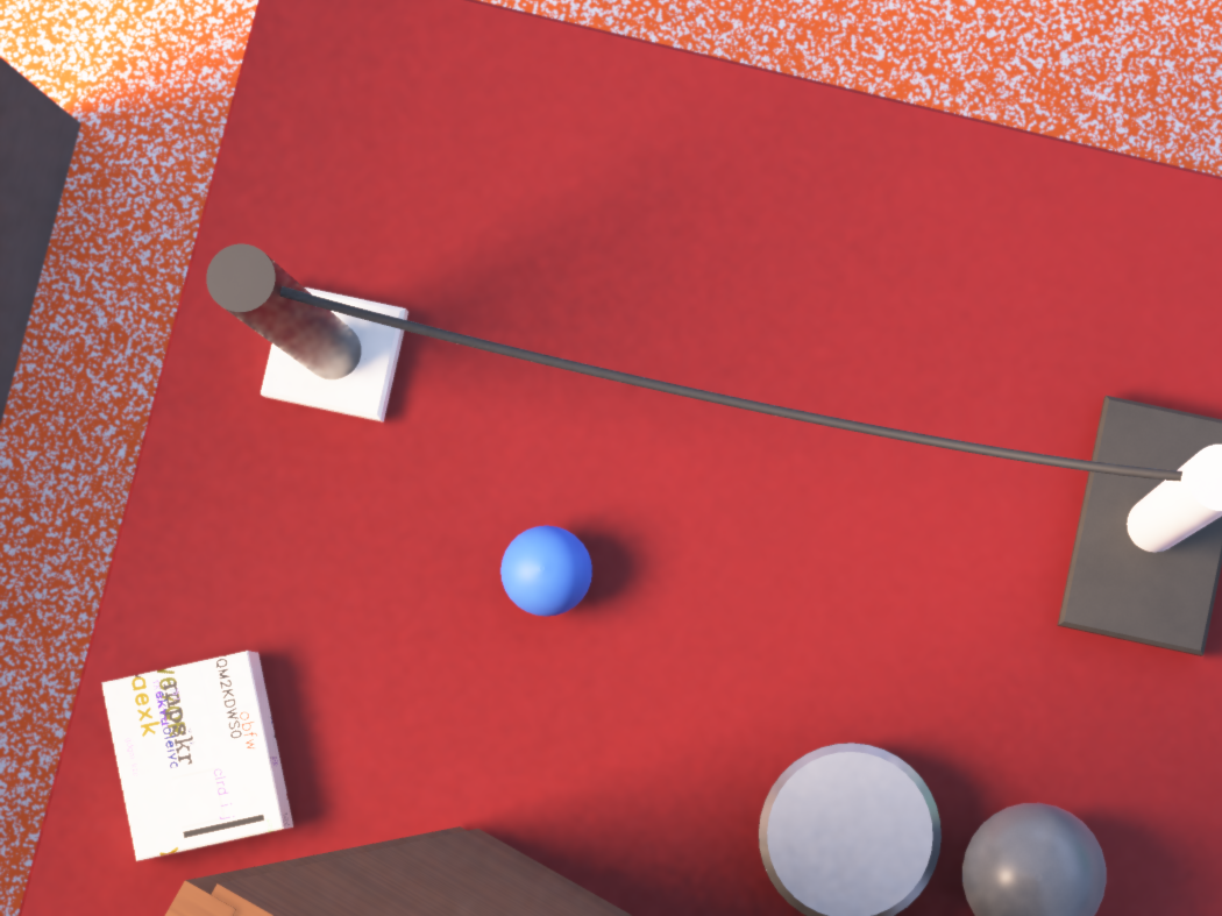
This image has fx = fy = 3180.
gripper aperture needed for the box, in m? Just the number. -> 0.07
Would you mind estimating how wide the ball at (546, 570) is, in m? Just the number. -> 0.04
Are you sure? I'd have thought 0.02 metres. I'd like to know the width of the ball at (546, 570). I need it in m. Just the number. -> 0.04
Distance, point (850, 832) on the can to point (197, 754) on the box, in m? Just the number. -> 0.31
